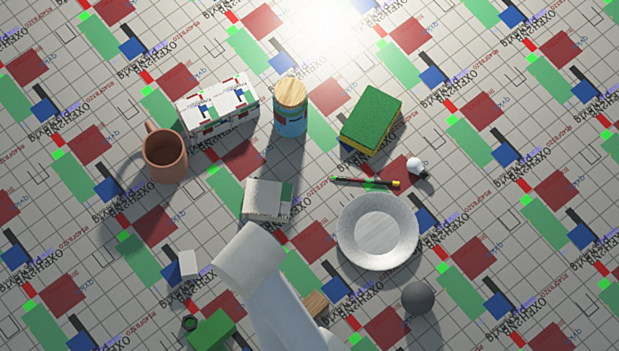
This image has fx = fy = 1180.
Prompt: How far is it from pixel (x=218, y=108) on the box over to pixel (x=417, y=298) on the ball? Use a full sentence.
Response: A straight line from pixel (x=218, y=108) on the box to pixel (x=417, y=298) on the ball would be 49 centimeters long.

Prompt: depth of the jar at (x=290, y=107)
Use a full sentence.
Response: The jar at (x=290, y=107) has a depth from the camera of 203 centimeters.

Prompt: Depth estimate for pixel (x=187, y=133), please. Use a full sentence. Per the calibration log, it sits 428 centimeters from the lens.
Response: The depth of pixel (x=187, y=133) is 428 centimeters.

